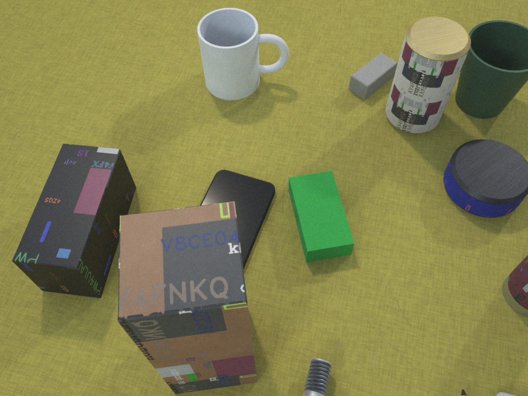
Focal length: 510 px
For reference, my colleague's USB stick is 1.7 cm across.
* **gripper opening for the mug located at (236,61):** 10.2 cm
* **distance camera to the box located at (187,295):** 29.5 cm
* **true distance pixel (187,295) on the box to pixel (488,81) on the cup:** 43.7 cm
